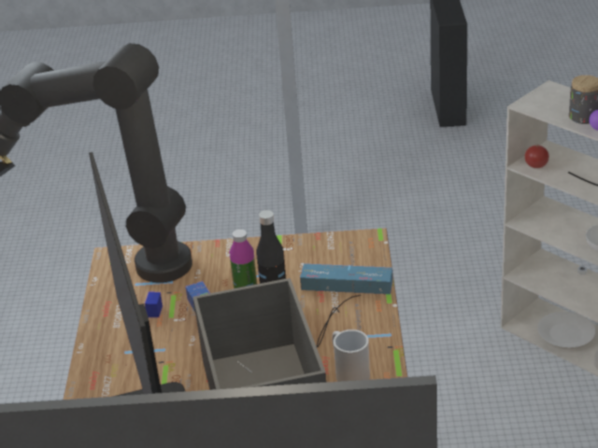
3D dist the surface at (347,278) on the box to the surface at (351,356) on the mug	0.32 m.
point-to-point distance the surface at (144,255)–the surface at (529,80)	2.81 m.
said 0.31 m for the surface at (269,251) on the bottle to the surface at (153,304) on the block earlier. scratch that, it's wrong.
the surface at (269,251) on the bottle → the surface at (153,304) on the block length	0.29 m.
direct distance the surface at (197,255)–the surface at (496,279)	1.5 m.
